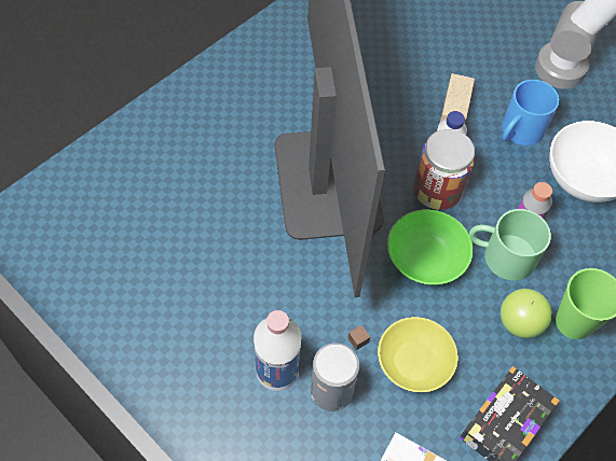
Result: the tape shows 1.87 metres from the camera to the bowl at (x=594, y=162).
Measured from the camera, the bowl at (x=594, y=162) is 1.87 metres away.
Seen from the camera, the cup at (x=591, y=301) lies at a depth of 1.67 metres.
